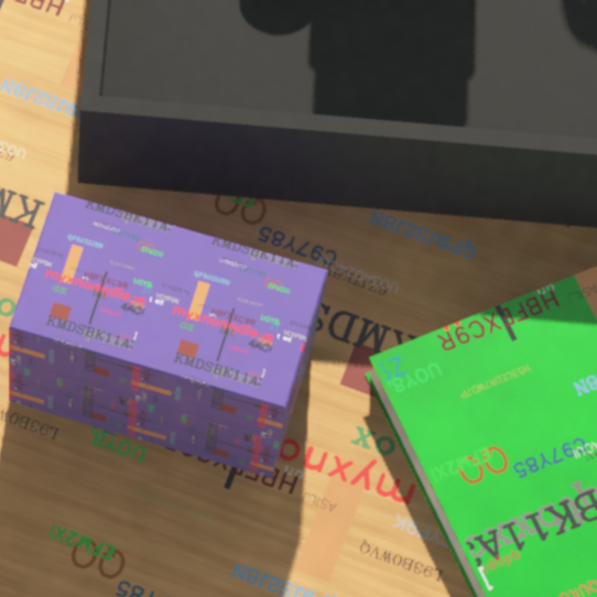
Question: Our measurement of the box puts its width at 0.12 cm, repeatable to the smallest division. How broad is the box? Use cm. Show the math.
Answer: 0.12 cm can't be right, so I'll go by the picture.
Distance ≈ 148.3 cm
Opposite edges: (21, 292), (303, 375)
Apparent size = √((303 - 21)² + (375 - 292)²) = 294 px
Focal length ≈ 3680 px
Physical size = distance · apparent size / focal length = 148.3 · 294 / 3680 = 11.8 cm
